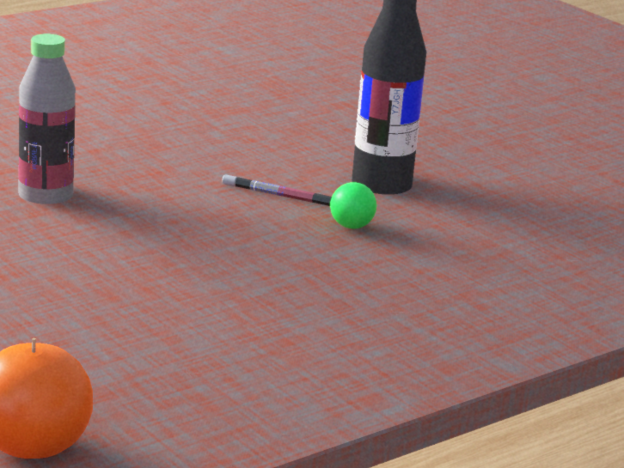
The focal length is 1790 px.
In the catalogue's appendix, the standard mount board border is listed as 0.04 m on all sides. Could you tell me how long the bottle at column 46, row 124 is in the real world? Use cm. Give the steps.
Depth ≈ 164.1 cm
Endpoints: (47, 34), (47, 203)
Apparent size = 203 - 34 = 169 px
True size = depth · apparent size / focal length = 164.1 · 169 / 1790 = 15.5 cm
